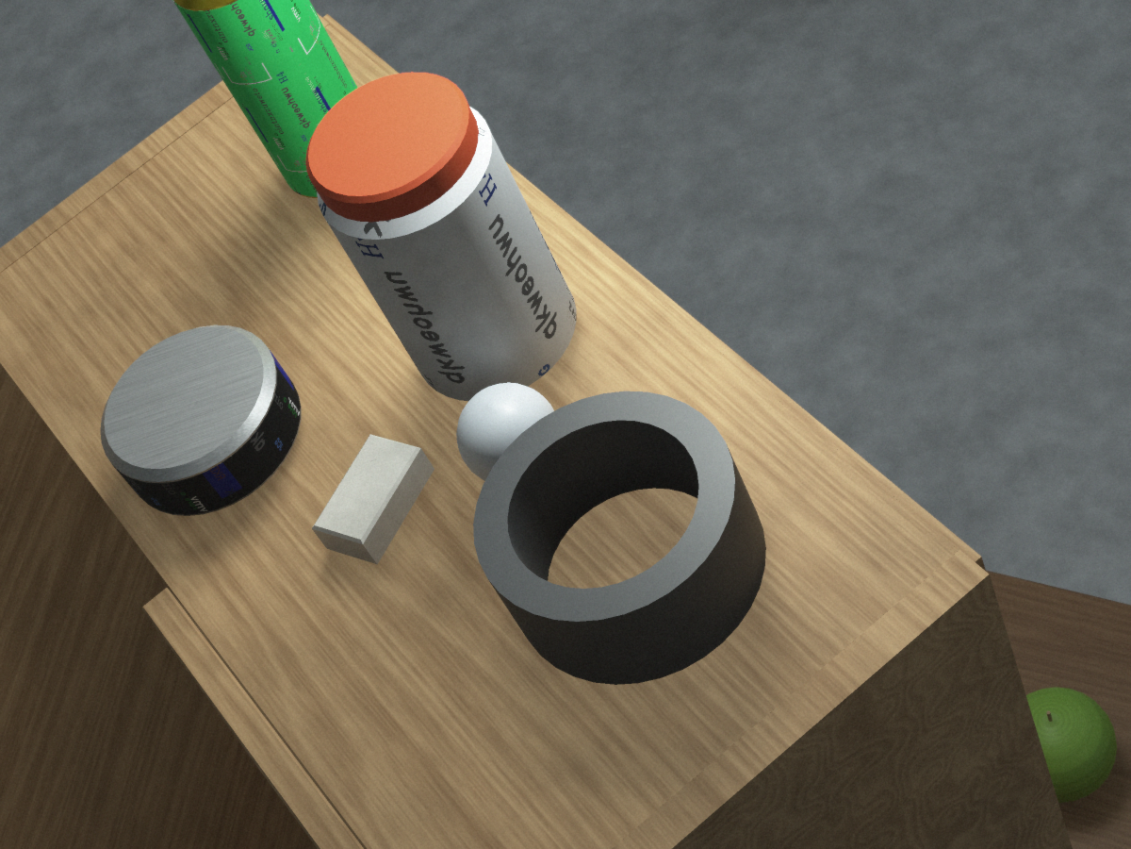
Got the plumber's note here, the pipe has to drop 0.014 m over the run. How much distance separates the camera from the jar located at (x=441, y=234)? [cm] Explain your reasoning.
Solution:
True span ≈ 7.3 cm
Endpoints: (361, 277), (522, 197)
Apparent span = sqrt((522 - 361)^2 + (277 - 197)^2) = 180 px
Focal length ≈ 2060 px
Distance = focal length * true span / apparent span = 2060 * 7.3 / 180 = 83.5 cm
